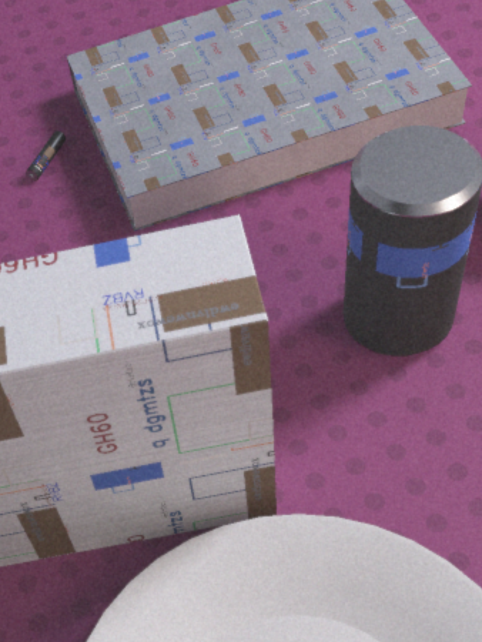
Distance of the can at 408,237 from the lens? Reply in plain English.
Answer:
I'd say 0.516 meters.
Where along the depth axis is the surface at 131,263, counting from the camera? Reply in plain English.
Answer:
Maybe 0.427 meters.
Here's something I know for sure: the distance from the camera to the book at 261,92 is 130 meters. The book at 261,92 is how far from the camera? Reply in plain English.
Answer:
130 meters can't be right. It looks like about 0.713 meters.
